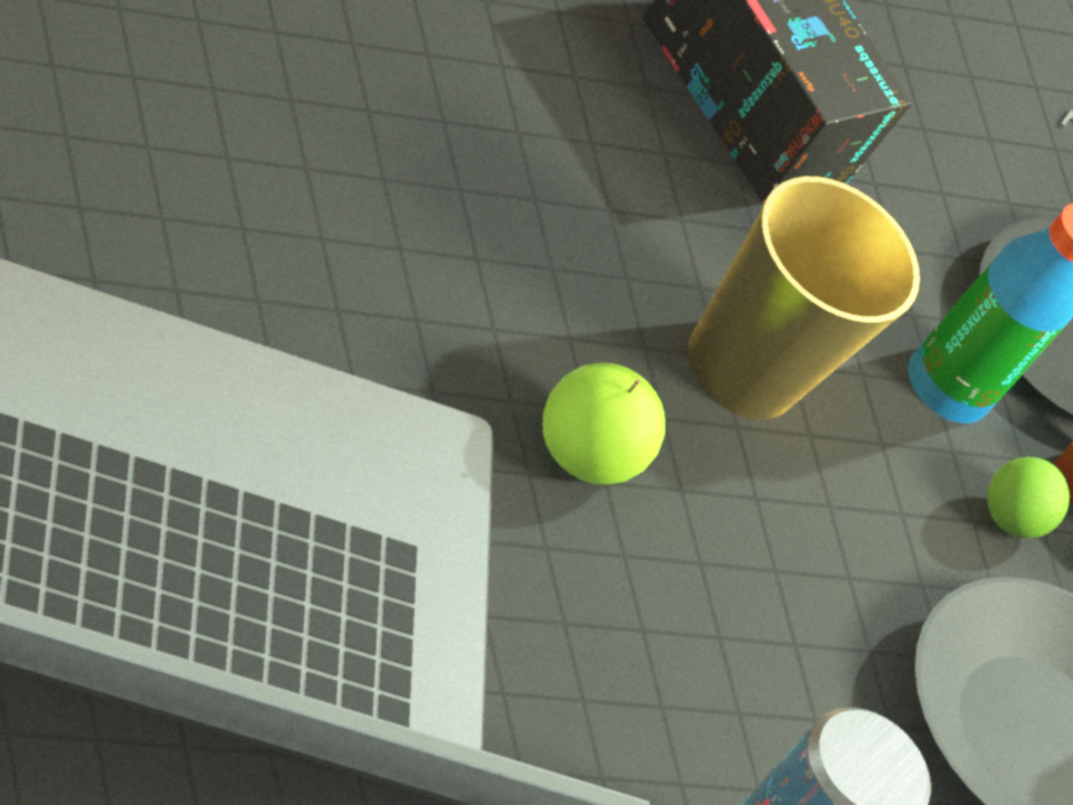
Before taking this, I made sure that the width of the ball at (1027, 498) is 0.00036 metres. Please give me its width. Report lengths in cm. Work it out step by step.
0.00036 metres can't be right, so I'll go by the picture.
Depth ≈ 287.0 cm
Edges: (987, 498), (1067, 498)
Apparent span = 1067 − 987 = 80 px
Focal length ≈ 5470 px
Actual span = depth × apparent span ÷ focal length = 287.0 × 80 ÷ 5470 = 4.2 cm
